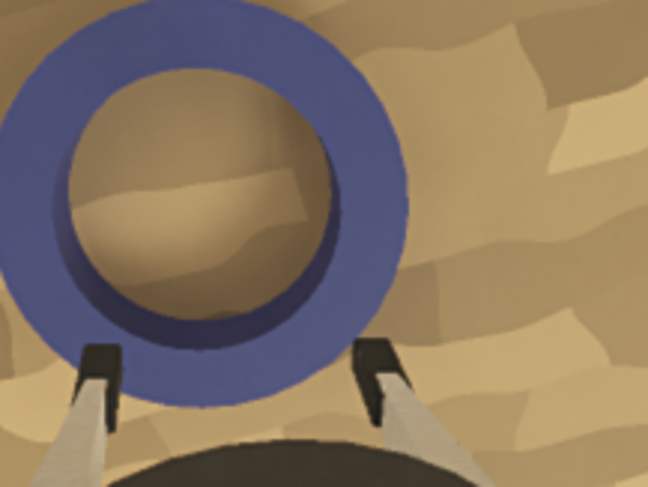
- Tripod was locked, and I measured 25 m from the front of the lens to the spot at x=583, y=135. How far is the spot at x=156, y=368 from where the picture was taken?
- about 23.2 cm
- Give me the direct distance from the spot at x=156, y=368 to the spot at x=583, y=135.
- about 13.6 cm
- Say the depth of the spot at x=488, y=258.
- about 25.9 cm
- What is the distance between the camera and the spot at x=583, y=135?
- 25 m can't be right. It looks like about 25.3 cm.
